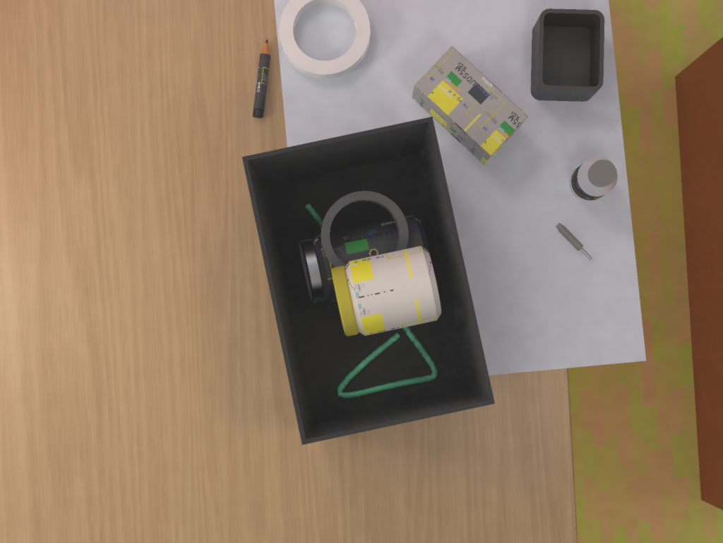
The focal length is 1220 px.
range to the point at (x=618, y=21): 222cm
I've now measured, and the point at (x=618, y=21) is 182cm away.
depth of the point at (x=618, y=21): 182cm
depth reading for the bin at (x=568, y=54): 120cm
